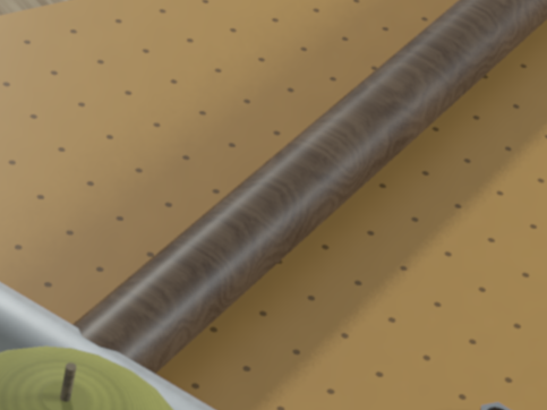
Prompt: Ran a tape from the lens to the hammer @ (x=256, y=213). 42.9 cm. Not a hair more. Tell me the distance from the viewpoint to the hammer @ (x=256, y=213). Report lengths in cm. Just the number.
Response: 42.9

